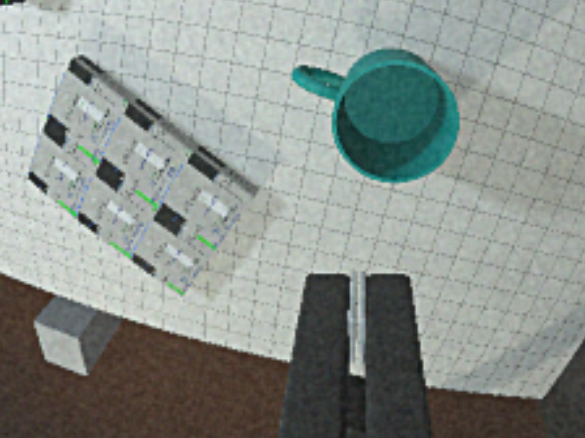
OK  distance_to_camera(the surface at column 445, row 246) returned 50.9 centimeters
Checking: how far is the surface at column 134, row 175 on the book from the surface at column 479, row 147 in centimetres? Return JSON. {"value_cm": 39.9}
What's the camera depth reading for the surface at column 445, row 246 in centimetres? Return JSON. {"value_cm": 50.9}
